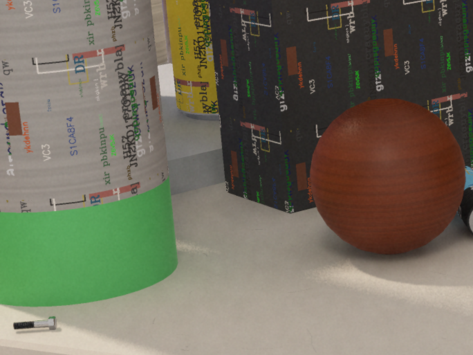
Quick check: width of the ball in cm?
approx. 6.6cm
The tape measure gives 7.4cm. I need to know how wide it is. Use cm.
7.4cm
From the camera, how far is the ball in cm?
approx. 76.2cm
